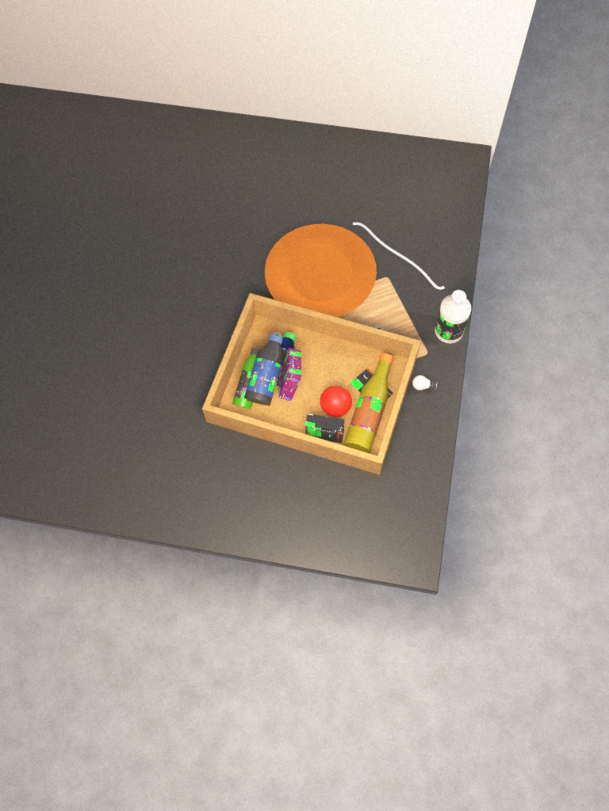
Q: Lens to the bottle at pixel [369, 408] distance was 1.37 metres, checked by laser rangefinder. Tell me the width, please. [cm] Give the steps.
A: Depth ≈ 137.0 cm (given)
Edge pixels: (359, 398), (384, 406)
Apparent size = √((384 − 359)² + (406 − 398)²) = 26 px
Focal length ≈ 840 px
Actual size = depth × apparent size / focal length = 137.0 × 26 / 840 = 4.2 cm
